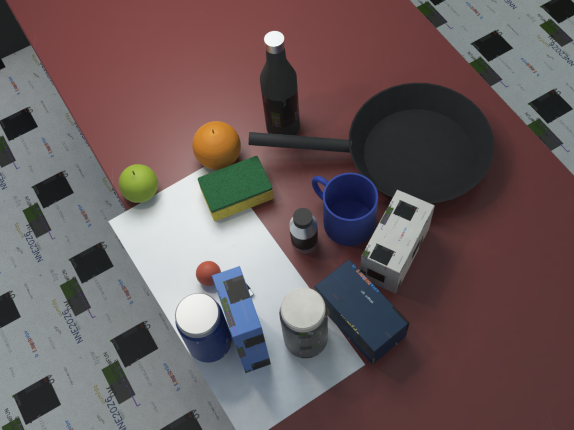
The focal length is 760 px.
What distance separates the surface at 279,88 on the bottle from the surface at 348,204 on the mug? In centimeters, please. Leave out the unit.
22.3
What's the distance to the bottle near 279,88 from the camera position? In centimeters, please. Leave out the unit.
120.5
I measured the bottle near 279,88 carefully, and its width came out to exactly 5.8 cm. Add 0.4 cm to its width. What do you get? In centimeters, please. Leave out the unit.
6.2
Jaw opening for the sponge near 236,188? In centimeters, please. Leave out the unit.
10.8
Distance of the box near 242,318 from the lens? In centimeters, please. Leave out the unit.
100.3
